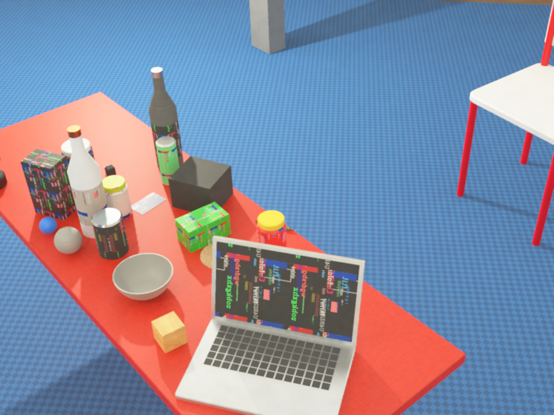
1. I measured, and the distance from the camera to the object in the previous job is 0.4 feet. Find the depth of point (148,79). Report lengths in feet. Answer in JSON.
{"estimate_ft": 12.5}
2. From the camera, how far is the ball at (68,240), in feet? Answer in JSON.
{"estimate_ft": 5.7}
